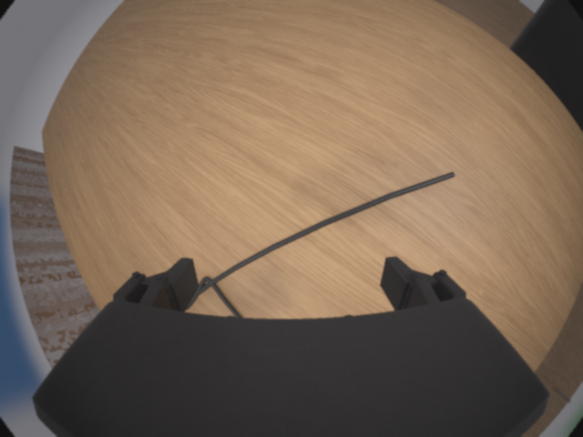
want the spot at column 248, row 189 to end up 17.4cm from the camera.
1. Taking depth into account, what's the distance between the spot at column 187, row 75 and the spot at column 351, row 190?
about 33.6cm
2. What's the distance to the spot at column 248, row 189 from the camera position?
about 25.8cm
